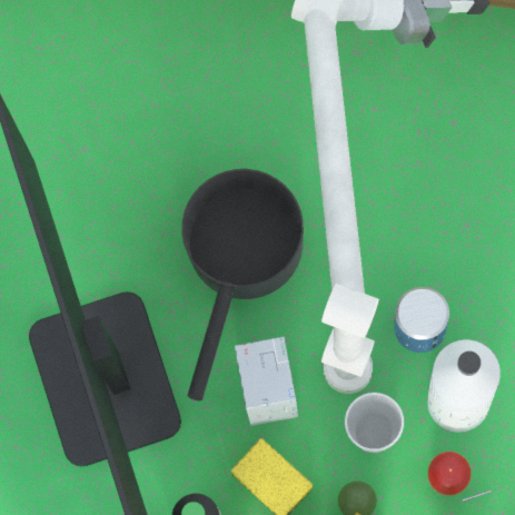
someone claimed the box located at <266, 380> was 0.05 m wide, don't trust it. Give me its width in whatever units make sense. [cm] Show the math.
Distance ≈ 313.4 cm
Edges: (243, 385), (291, 376)
Apparent span = √((291 − 243)² + (385 − 376)²) = 49 px
Focal length ≈ 2330 px
Physical span = distance × apparent span / focal length = 313.4 × 49 / 2330 = 6.6 cm
